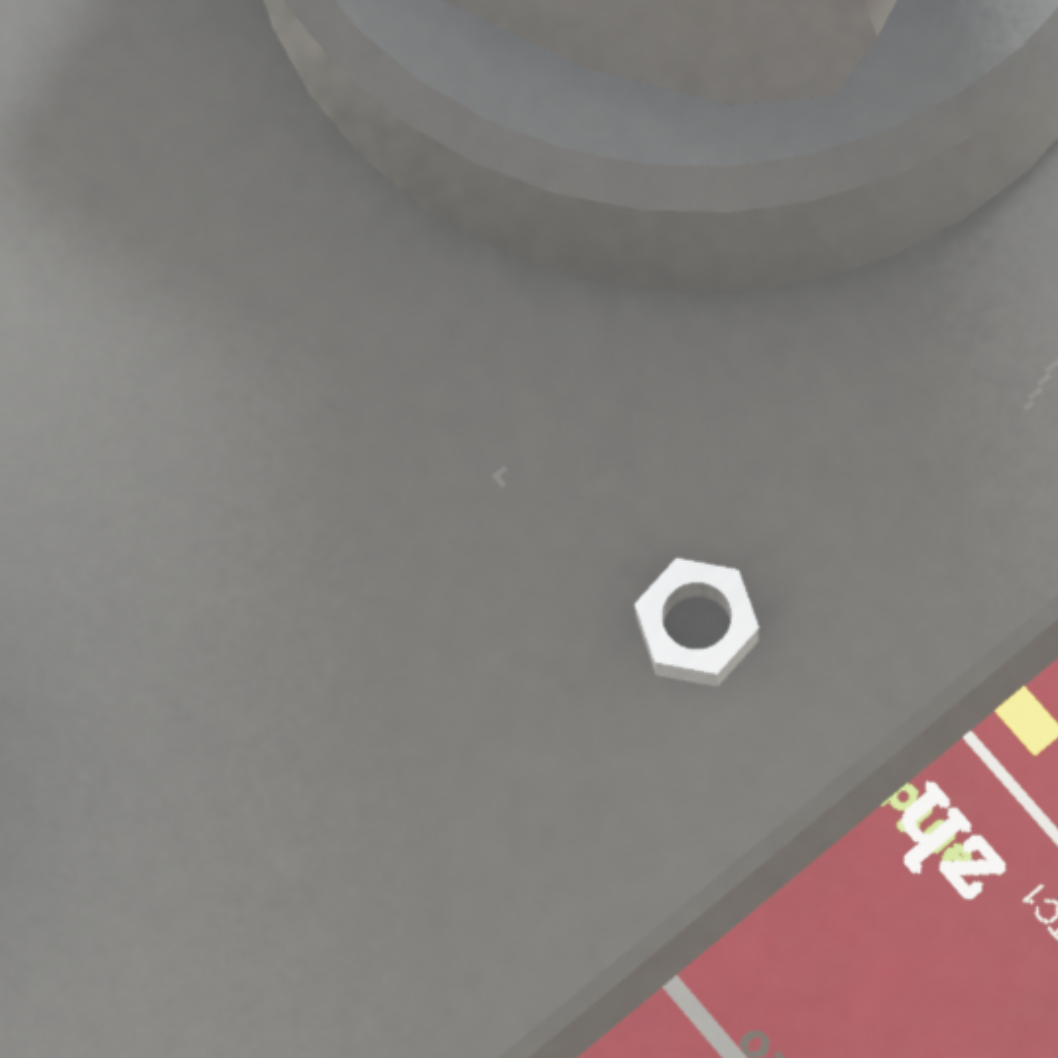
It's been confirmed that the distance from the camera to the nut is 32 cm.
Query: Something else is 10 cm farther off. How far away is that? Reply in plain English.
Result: That comes to 42 cm.
